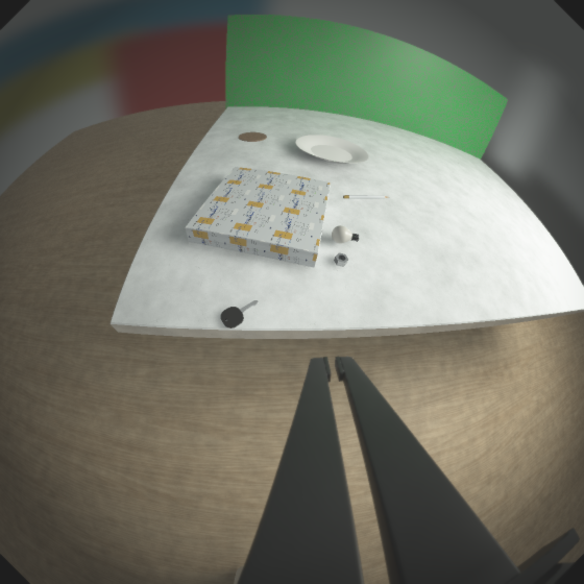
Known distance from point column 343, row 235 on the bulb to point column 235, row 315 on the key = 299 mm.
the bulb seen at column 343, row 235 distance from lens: 536 mm
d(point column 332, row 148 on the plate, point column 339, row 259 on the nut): 676 mm
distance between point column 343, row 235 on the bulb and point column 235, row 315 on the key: 299 mm
